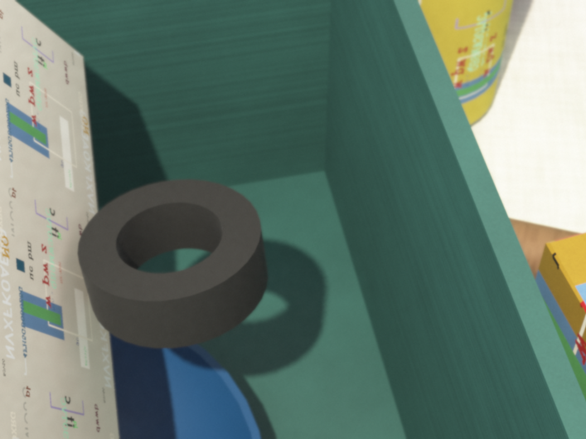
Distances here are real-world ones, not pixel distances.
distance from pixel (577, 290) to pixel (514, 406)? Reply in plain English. About 1.5 in apart.
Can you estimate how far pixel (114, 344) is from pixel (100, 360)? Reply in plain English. About 3.8 in.
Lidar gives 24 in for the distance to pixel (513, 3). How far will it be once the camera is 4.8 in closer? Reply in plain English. That comes to 19.2 in.
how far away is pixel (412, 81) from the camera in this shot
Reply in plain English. Depth: 13.9 in.
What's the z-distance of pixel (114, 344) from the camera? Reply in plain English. It's 17.7 in away.
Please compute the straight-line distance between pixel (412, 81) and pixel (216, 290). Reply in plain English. I get 3.4 in.
